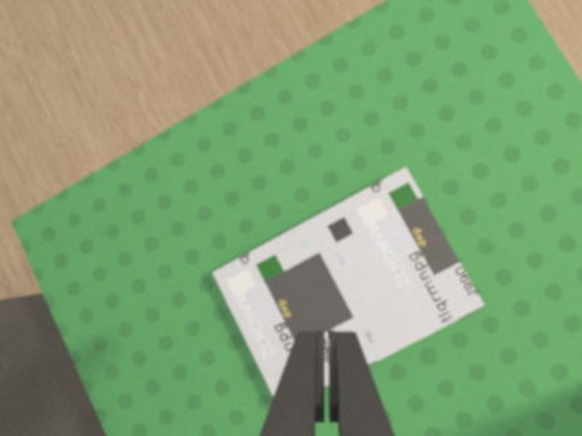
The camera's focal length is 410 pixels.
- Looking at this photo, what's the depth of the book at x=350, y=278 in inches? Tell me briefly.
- The depth is 13 in.
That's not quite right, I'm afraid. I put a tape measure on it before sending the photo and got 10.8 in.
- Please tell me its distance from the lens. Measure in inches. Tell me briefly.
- Depth: 10.8 in.
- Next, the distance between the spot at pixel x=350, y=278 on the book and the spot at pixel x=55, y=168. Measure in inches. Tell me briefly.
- It comes to 41.4 in.
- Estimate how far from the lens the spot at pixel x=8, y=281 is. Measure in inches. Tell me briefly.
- It's 43.2 in away.
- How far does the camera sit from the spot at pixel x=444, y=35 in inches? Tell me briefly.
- The camera is 11.5 in from the spot at pixel x=444, y=35.
